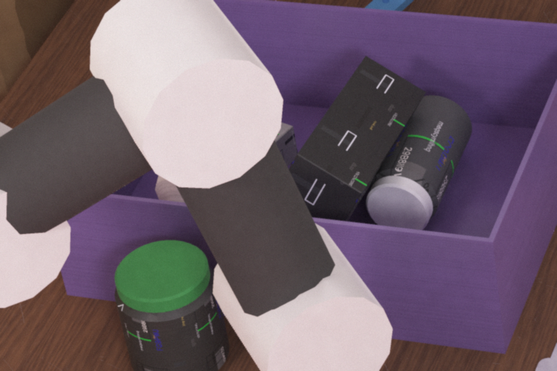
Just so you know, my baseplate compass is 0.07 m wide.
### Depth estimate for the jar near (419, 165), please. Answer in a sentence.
The jar near (419, 165) has a depth from the camera of 1.99 m.

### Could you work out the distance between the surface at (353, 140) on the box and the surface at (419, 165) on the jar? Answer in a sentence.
The direct distance between the surface at (353, 140) on the box and the surface at (419, 165) on the jar works out to 0.08 m.

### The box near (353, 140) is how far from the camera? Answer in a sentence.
The box near (353, 140) has a depth from the camera of 1.93 m.

